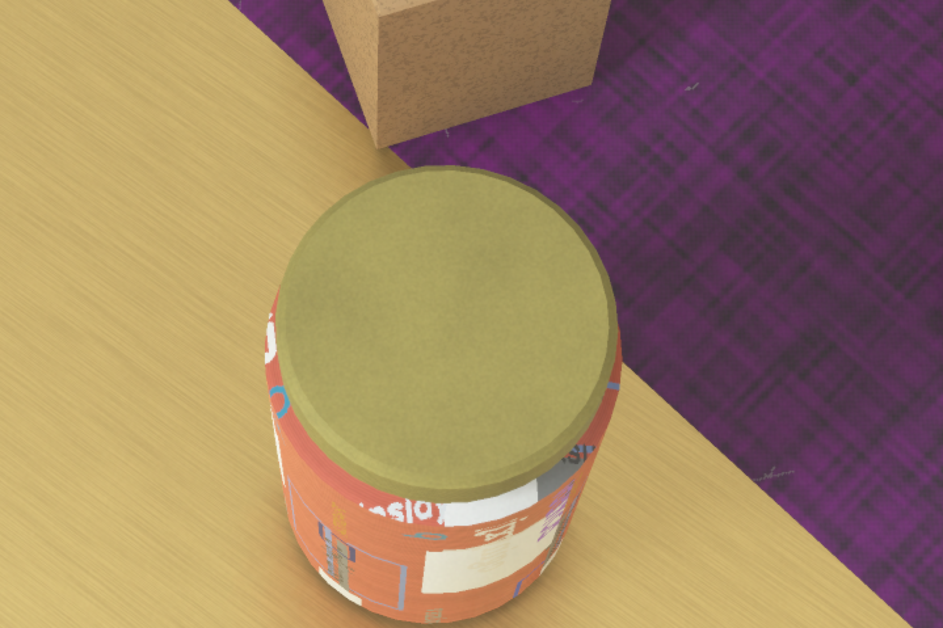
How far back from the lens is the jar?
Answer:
around 39.6 cm
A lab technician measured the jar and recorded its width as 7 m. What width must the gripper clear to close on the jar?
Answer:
Roughly 7 cm. The 7 m figure must have the wrong number or unit.
